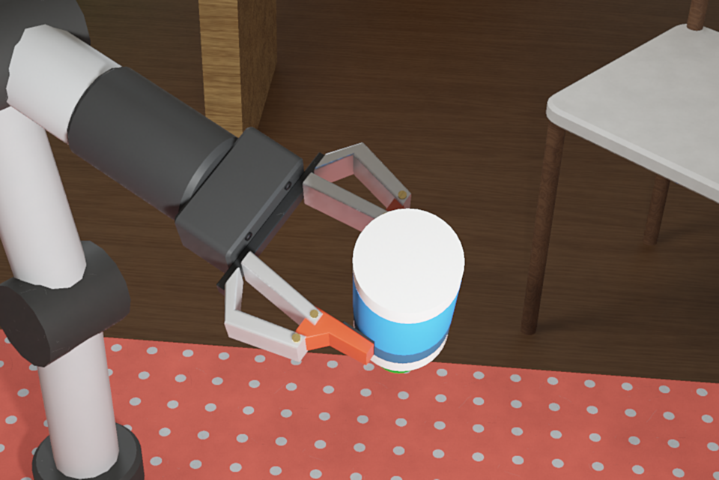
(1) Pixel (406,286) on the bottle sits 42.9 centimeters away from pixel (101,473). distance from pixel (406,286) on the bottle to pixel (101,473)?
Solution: 42.9 centimeters
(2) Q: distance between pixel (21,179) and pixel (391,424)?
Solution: roughly 35 centimeters
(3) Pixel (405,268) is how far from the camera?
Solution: roughly 46.6 centimeters
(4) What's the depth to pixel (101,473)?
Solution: roughly 82 centimeters
